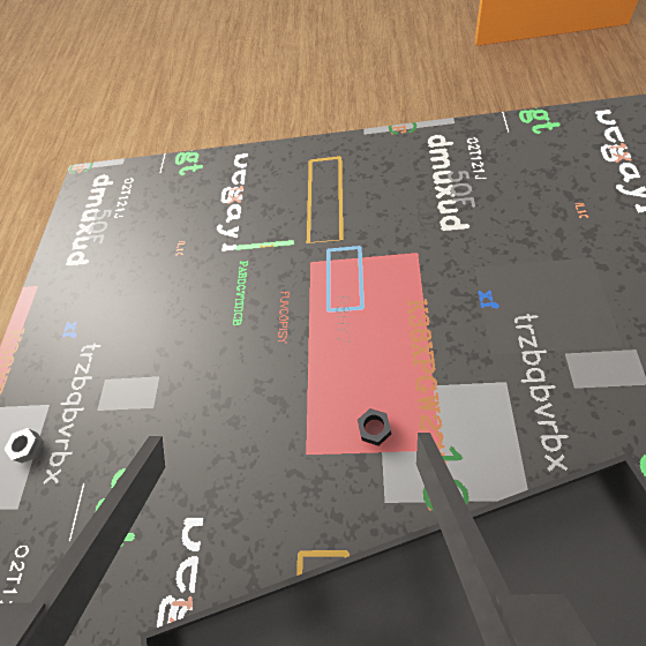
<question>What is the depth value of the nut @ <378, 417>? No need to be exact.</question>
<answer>12 inches.</answer>
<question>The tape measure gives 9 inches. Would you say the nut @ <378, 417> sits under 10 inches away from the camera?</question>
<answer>Yes.</answer>
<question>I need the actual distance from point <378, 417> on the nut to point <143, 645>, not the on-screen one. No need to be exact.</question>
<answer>5 inches.</answer>
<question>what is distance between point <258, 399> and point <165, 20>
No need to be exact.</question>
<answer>81 inches.</answer>
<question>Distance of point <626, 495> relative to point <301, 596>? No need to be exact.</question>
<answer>6 inches.</answer>
